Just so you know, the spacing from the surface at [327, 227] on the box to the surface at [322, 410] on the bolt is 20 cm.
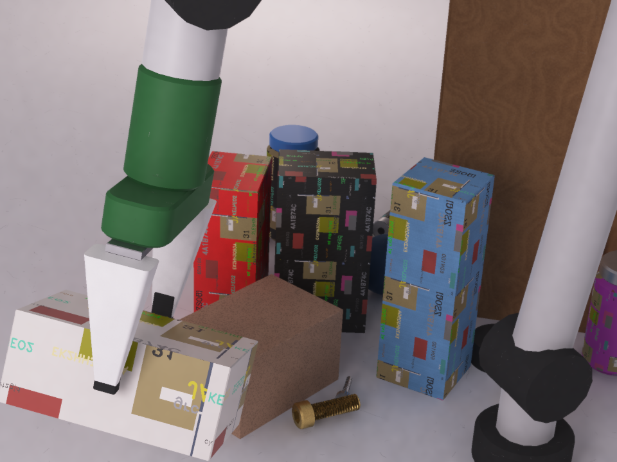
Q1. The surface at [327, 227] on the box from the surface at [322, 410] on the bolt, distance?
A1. 20 cm.

